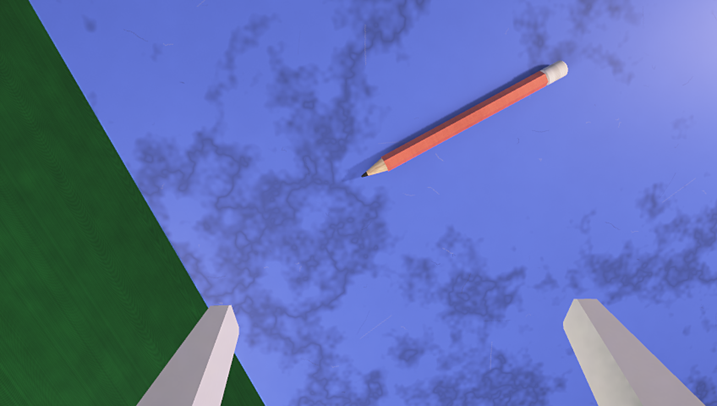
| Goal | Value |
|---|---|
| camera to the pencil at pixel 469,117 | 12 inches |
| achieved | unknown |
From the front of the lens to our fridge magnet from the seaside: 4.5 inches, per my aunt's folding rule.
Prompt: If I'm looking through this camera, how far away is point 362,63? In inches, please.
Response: 9.6 inches

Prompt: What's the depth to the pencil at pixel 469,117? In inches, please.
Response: 9.7 inches

